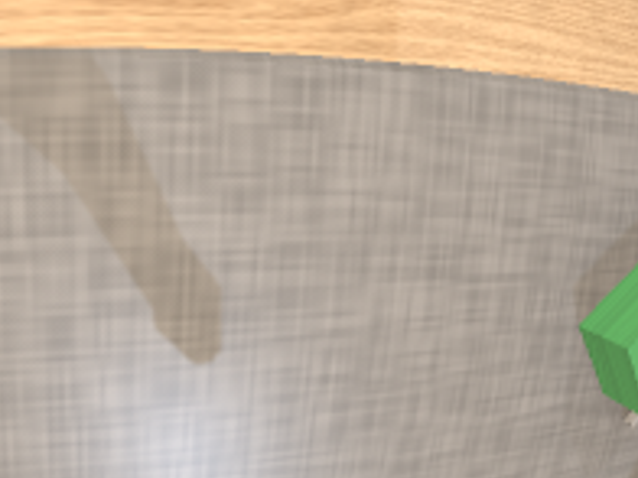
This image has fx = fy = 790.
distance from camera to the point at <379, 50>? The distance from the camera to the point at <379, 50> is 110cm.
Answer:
110cm
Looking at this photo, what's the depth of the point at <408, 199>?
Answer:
18.1cm
